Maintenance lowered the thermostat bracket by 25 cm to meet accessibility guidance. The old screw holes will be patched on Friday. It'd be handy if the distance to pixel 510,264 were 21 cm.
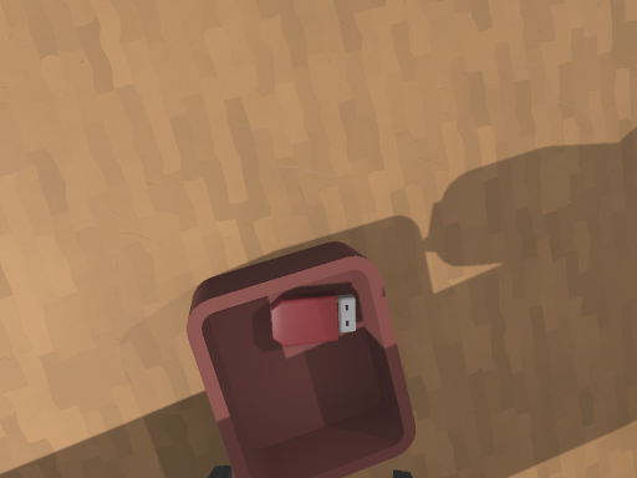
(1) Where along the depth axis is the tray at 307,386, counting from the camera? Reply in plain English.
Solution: In camera coordinates, the tray at 307,386 has a depth of 26.2 cm.
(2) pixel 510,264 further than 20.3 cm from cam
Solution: yes
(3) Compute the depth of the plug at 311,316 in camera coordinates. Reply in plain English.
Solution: Relative to the camera, the plug at 311,316 sits at a depth of 24.2 cm.
